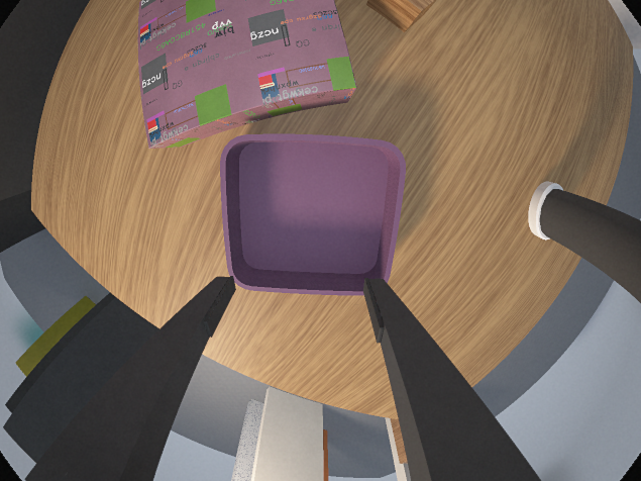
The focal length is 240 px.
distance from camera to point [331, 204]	25.6 centimeters
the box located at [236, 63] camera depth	15 centimeters
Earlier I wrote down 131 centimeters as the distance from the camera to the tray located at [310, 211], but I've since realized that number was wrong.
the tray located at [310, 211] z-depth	25.8 centimeters
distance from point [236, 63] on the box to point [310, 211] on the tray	16.7 centimeters
